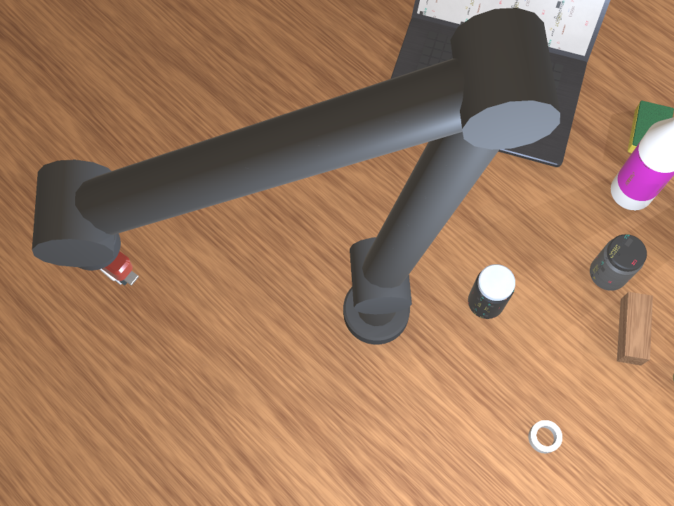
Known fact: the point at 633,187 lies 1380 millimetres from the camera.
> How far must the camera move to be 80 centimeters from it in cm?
It works out to 58 centimeters.
